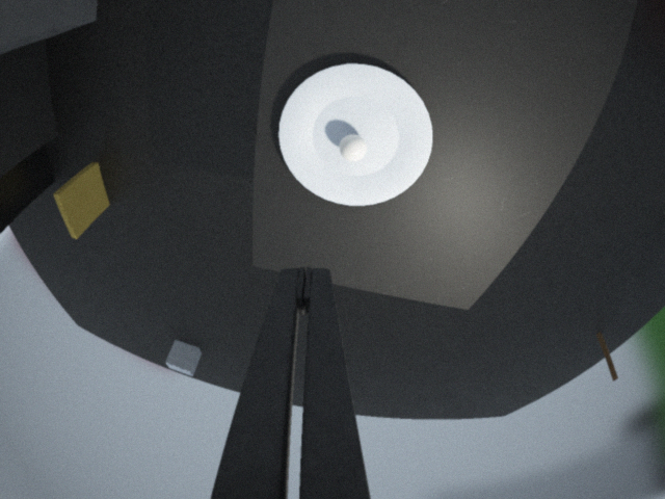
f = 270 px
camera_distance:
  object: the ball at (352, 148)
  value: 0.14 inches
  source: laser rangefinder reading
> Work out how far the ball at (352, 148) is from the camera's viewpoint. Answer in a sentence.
I think there's been a mix-up: it looks like 14.2 inches, not 0.14 inches.
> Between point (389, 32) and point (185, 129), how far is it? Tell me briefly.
Just about 46.7 inches.
